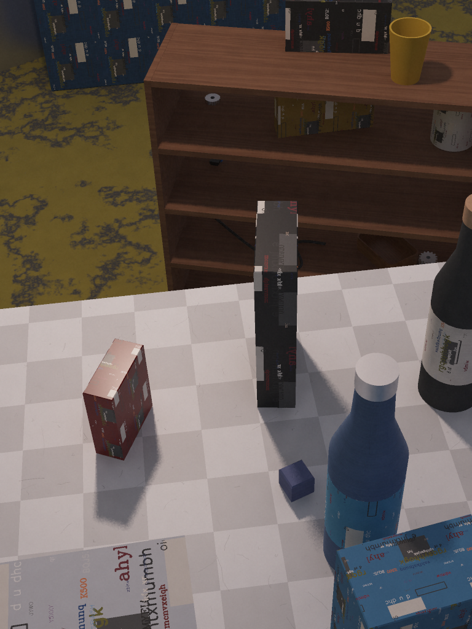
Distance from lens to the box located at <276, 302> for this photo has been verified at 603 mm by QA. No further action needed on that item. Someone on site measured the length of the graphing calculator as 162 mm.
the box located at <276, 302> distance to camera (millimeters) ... 603
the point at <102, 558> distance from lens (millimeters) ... 598
